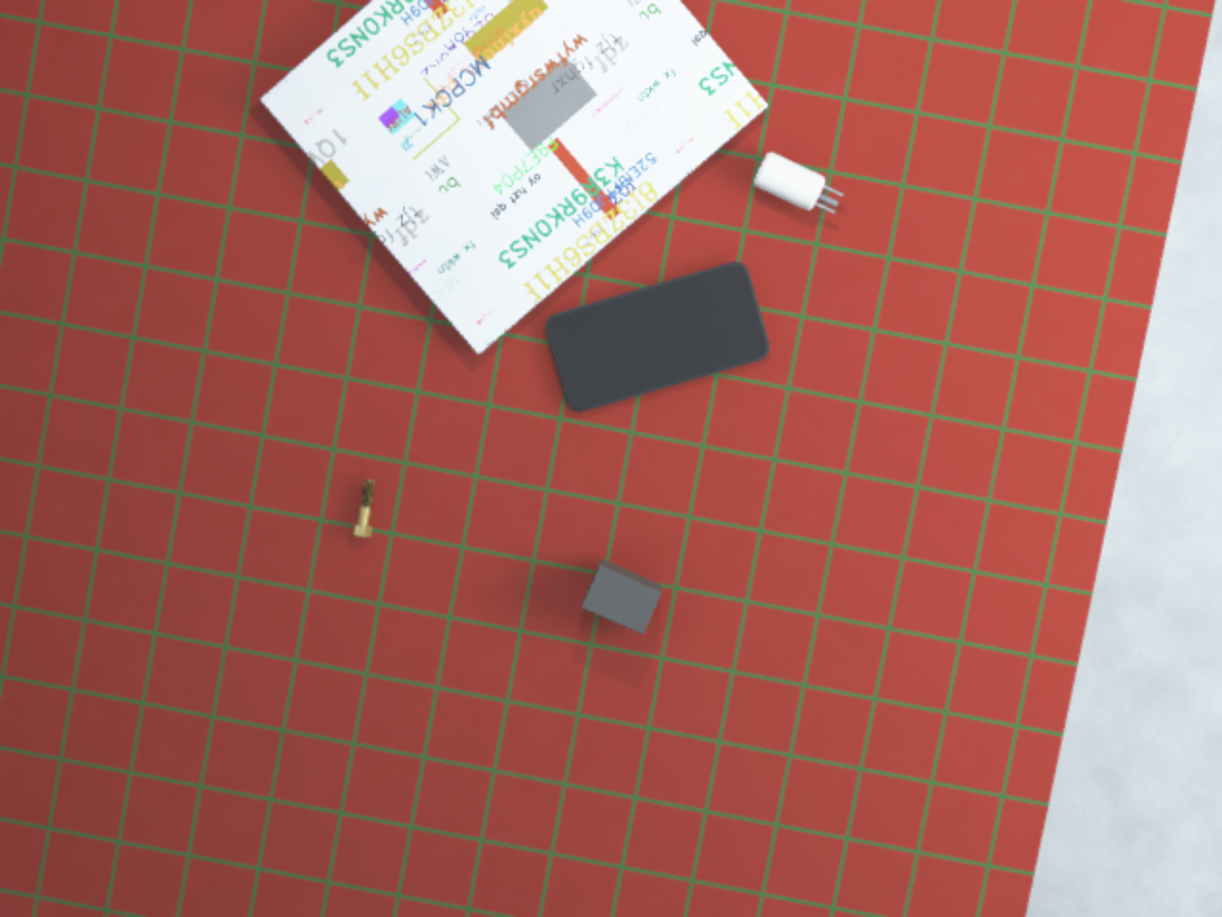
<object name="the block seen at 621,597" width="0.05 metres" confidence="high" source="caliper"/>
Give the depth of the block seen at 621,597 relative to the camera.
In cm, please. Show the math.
Real span ≈ 5.0 cm (your figure)
Endpoints: (592, 583), (653, 610)
Span in pixels = √((653 - 592)² + (610 - 583)²) = 67 px
Focal length ≈ 2240 px
Distance from the camera = focal length × real span / span in pixels = 2240 × 5.0 / 67 = 167.2 cm
